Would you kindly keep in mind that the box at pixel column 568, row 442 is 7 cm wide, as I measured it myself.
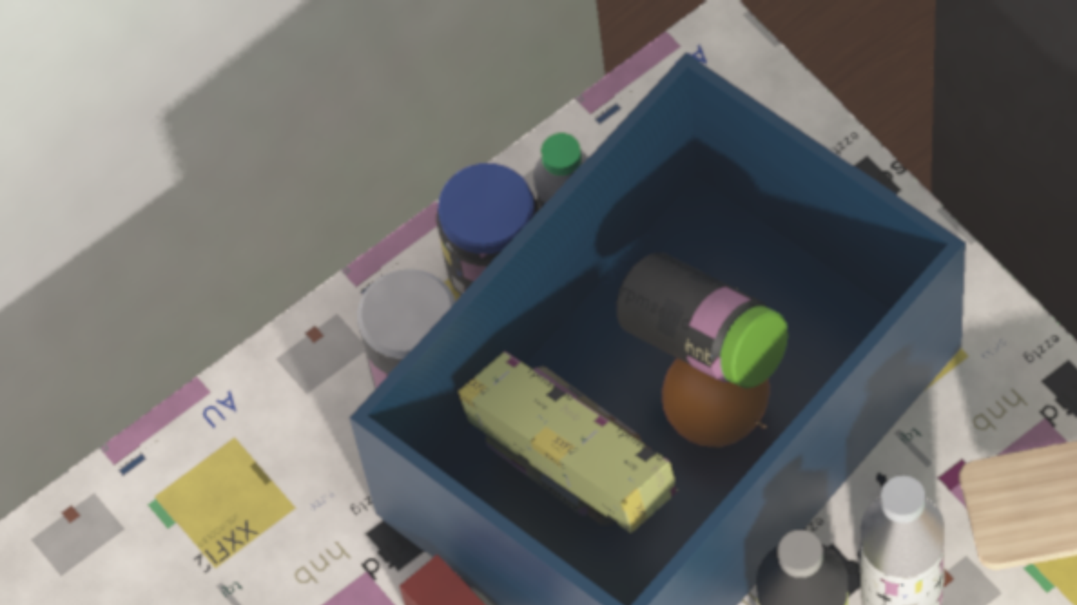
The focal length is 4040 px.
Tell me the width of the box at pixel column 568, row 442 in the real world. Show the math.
Actual size = 7.0 cm (as stated)
Answer: 7.0 cm
